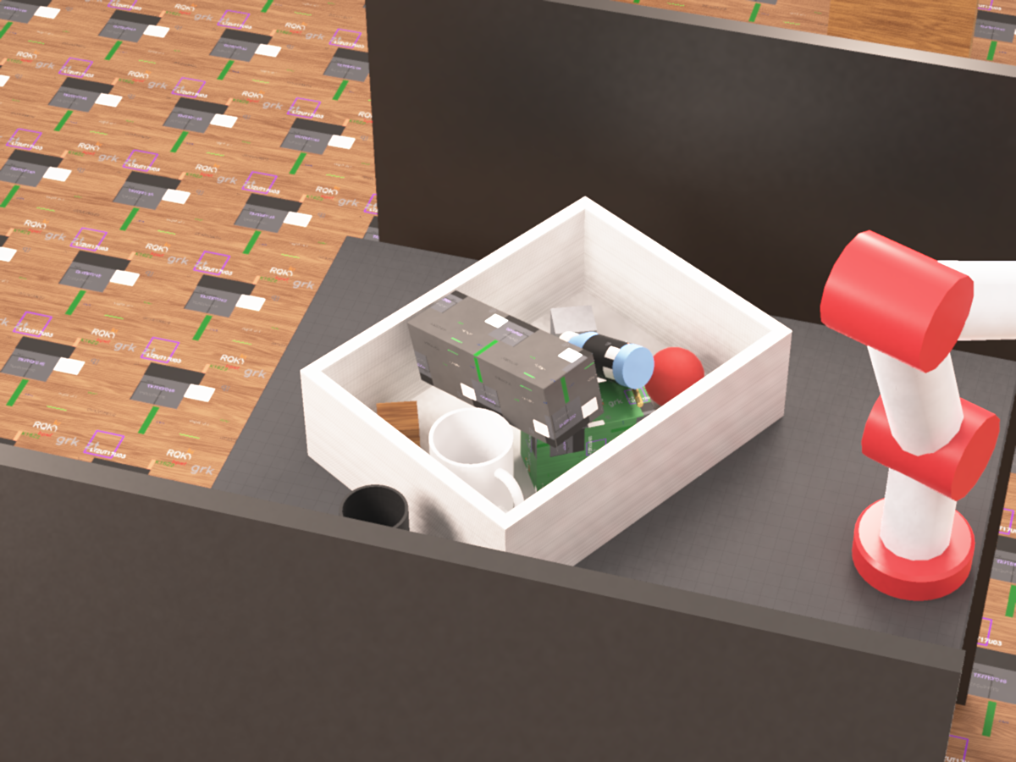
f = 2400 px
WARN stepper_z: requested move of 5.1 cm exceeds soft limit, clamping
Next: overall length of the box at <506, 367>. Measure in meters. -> 0.22 m
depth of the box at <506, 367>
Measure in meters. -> 2.34 m
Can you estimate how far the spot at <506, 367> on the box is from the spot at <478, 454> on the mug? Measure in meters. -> 0.13 m
